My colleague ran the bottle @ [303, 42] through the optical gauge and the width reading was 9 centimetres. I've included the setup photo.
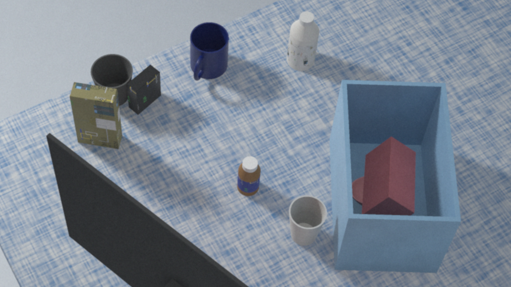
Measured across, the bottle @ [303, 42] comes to 9 centimetres.
